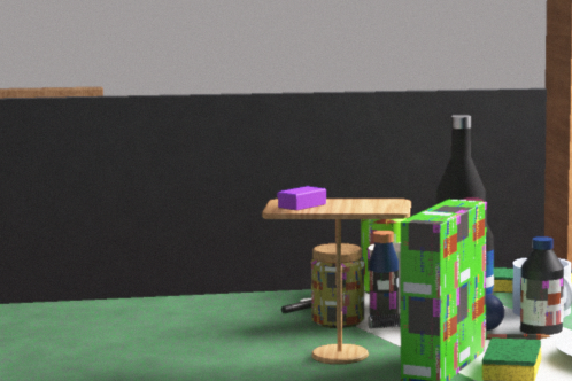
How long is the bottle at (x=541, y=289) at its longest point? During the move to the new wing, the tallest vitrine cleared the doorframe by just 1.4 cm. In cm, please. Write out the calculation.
Depth ≈ 206.6 cm
Endpoints: (542, 236), (542, 333)
Size in pixels = 333 − 236 = 97 px
Focal length ≈ 1420 px
Actual size = depth × size in pixels / focal length = 206.6 × 97 / 1420 = 14.1 cm
